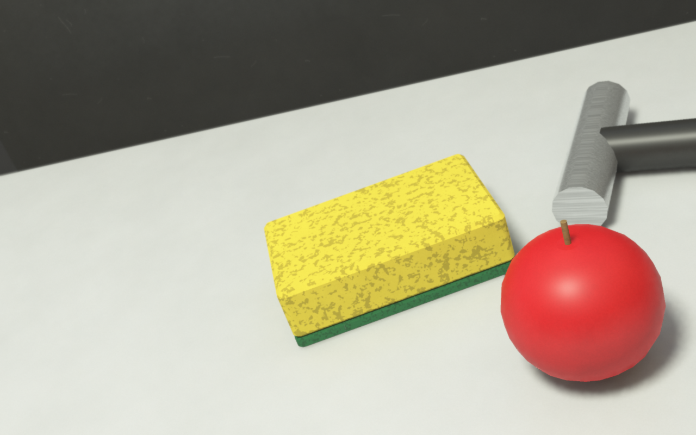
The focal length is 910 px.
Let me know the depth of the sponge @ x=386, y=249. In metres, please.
0.428
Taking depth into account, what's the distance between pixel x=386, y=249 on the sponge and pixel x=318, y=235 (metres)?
0.045
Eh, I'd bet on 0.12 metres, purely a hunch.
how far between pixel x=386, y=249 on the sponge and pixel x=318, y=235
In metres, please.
0.045
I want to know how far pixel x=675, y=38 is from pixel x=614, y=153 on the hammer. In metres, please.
0.171
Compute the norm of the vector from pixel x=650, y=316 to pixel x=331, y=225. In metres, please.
0.177
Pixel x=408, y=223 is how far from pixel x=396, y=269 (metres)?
0.027
